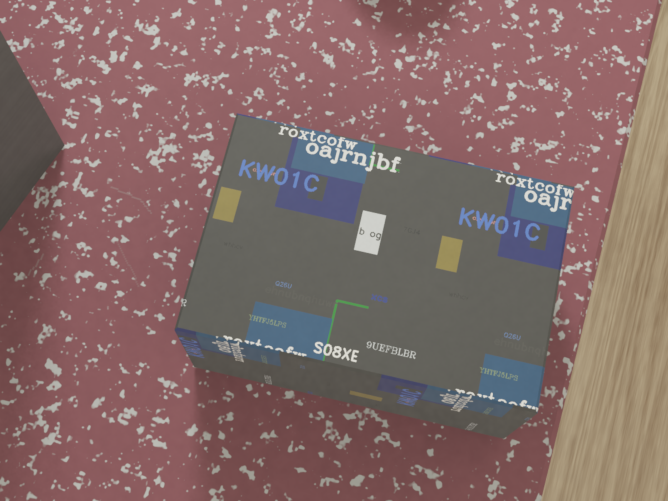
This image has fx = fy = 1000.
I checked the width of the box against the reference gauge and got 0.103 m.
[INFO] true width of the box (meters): 0.103
